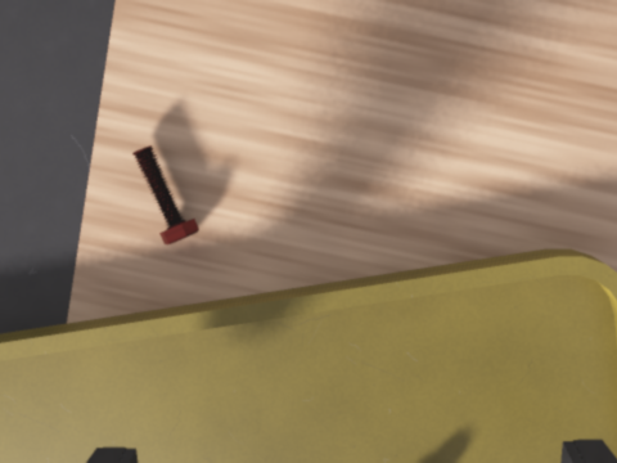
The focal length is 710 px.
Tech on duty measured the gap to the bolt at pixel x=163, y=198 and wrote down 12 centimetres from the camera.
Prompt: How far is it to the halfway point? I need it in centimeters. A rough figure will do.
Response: 6 centimetres

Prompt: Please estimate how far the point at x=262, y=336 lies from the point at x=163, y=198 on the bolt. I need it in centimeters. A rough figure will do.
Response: 3 centimetres

